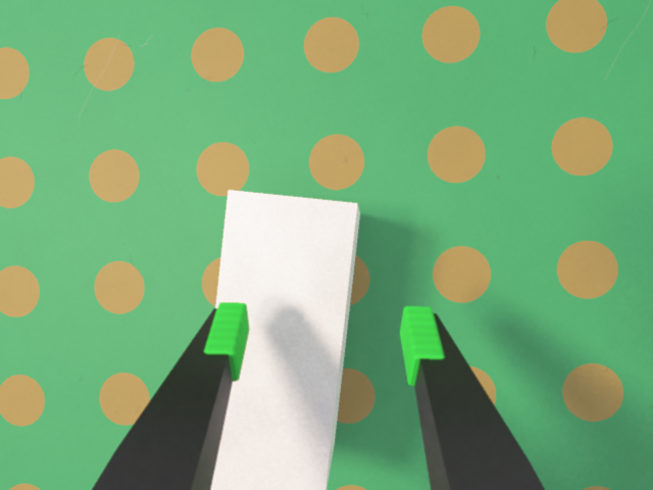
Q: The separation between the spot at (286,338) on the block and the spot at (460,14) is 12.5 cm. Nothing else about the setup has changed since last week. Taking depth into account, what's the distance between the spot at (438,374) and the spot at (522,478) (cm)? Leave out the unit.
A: 2.3
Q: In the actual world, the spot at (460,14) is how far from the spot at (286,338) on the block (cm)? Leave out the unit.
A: 12.5
